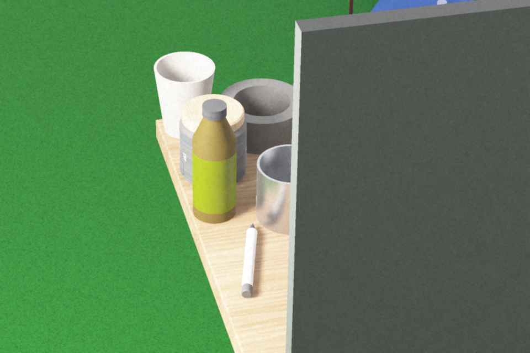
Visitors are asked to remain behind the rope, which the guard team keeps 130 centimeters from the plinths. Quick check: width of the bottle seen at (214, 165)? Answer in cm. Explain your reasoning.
Distance from the camera ≈ 217.4 cm
Edge pixels: (192, 161), (236, 161)
Size in pixels = 236 - 192 = 44 px
Focal length ≈ 1790 px
Actual size = distance from the camera · size in pixels / focal length = 217.4 · 44 / 1790 = 5.3 cm
